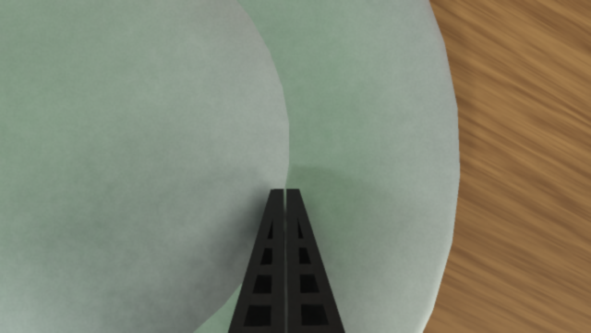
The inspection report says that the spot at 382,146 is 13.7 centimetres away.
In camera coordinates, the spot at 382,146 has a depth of 13.7 centimetres.
